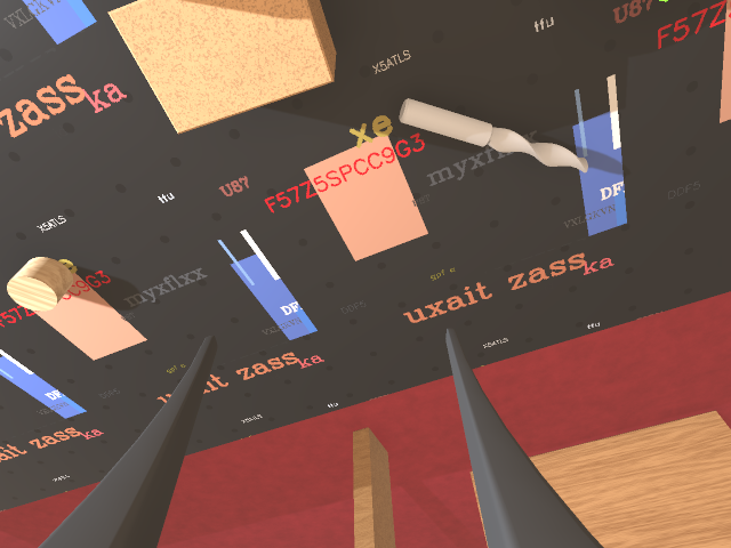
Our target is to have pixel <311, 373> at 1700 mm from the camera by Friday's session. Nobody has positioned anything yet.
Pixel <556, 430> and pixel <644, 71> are 1631 mm apart.
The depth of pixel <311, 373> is 361 mm.
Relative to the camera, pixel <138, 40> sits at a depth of 161 mm.
